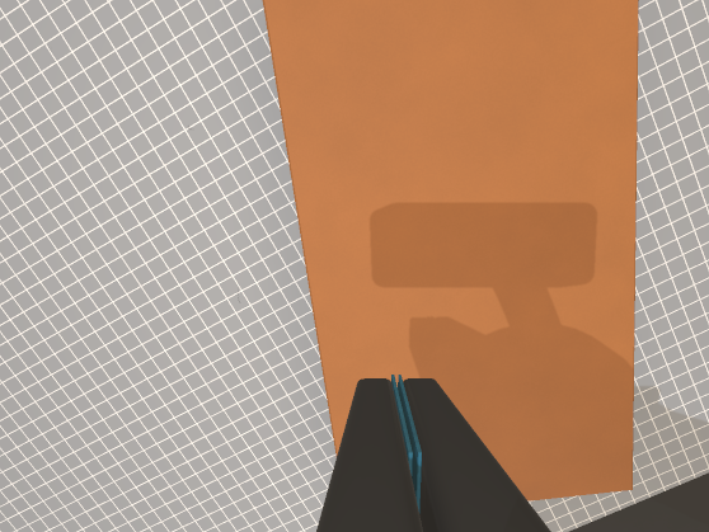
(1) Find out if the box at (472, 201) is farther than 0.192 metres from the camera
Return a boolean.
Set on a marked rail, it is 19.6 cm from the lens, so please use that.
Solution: True.
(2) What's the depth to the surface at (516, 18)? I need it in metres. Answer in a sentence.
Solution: It's 0.181 metres away.
